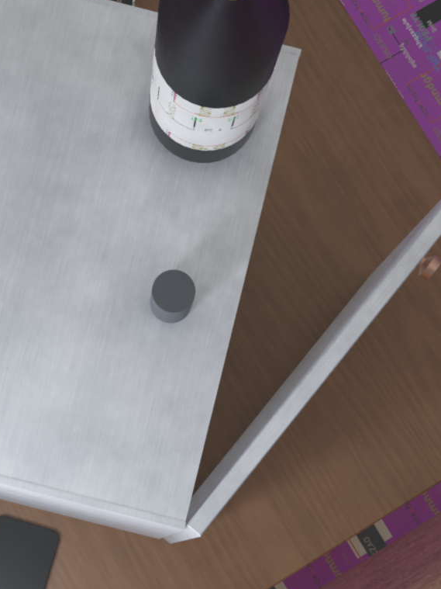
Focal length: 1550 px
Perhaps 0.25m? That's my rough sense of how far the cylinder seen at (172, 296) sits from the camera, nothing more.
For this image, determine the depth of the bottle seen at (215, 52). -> Estimated at 1.012m.
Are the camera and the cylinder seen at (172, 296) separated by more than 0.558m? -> yes
